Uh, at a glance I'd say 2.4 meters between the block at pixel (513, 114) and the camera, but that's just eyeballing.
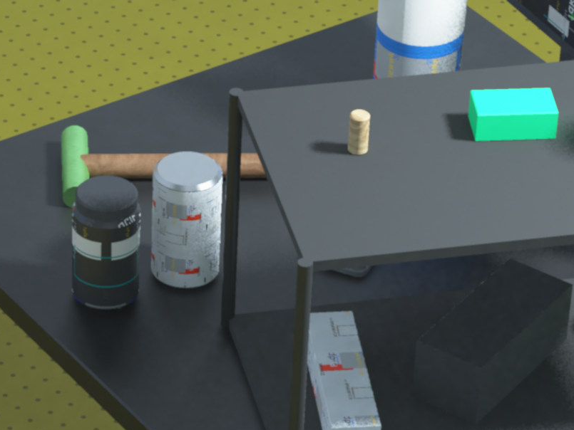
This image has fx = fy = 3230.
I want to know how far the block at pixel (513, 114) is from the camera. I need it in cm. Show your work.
Real size ≈ 4.6 cm
Endpoints: (512, 90), (514, 139)
Size in the image = √((514 - 512)² + (139 - 90)²) = 49 px
Depth = focal length × real size / size in the image = 3230 × 4.6 / 49 = 303.2 cm
